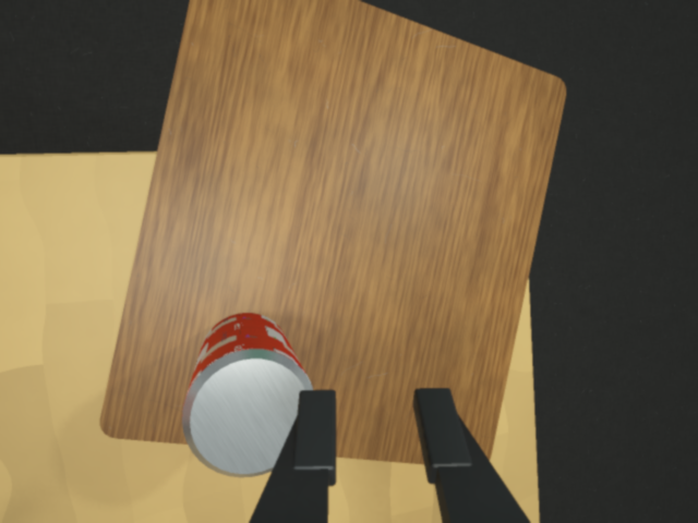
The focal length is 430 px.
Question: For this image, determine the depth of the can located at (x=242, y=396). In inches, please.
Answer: 8.3

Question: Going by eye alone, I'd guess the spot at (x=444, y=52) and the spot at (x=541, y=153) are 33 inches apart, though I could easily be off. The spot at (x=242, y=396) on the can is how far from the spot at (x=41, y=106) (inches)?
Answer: 36.8

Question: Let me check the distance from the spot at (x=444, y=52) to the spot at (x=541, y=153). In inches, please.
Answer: 5

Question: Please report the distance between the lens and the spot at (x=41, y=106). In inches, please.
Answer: 33.7

